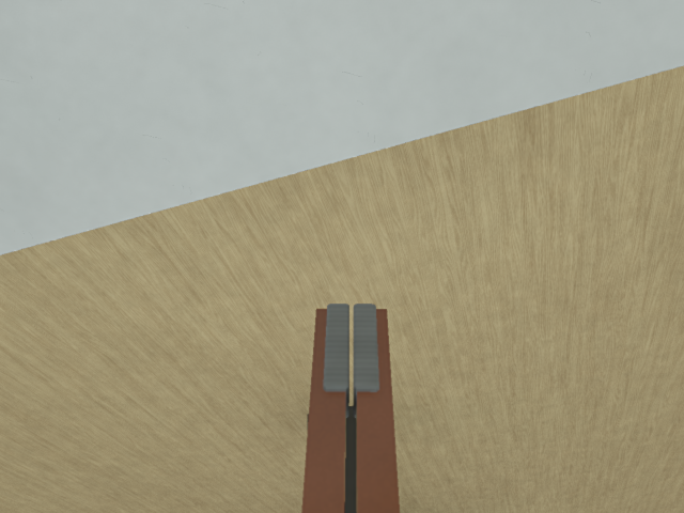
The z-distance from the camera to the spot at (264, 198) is 1.25 m.
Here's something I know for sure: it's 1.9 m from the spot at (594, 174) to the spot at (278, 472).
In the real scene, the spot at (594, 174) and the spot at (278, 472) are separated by 1.9 m, point to point.
